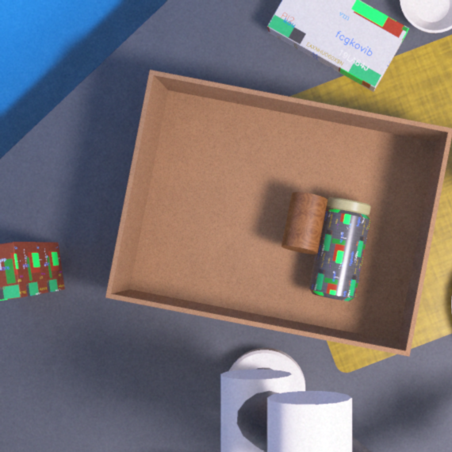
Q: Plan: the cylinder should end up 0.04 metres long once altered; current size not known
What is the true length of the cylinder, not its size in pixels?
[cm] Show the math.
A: Distance: about 121.3 cm
Opposite edges: (298, 252), (310, 193)
Size in the image = sqrt((310 - 298)^2 + (252 - 193)^2) = 60 px
Focal length: about 900 px
Real size = distance * size in the image / focal length = 121.3 * 60 / 900 = 8.1 cm
